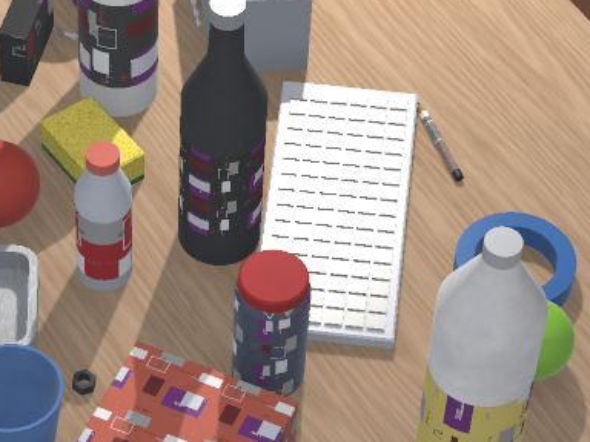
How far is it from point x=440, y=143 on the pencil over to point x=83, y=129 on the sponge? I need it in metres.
0.34 m

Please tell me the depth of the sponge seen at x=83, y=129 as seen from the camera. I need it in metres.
2.38 m

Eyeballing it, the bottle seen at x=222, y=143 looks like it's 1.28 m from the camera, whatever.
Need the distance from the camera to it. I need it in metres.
2.2 m

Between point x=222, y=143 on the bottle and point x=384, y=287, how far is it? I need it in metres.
0.22 m

